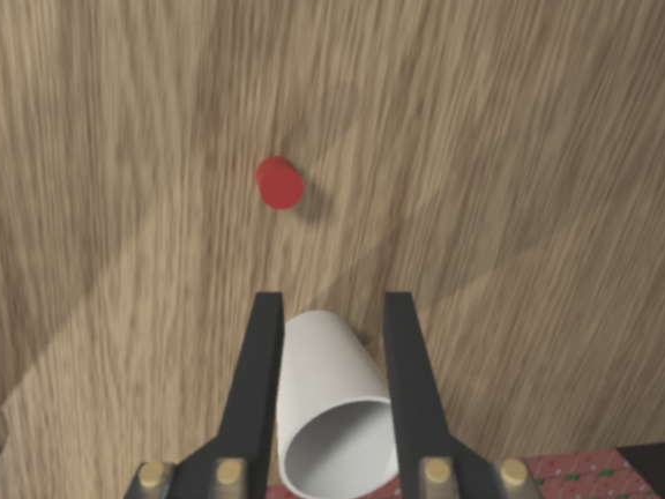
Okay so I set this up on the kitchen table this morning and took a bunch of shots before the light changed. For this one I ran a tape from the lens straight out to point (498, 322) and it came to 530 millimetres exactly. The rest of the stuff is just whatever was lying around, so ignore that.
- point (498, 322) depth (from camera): 530 millimetres
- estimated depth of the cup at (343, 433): 436 millimetres
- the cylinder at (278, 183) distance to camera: 368 millimetres
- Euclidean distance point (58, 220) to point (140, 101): 108 millimetres
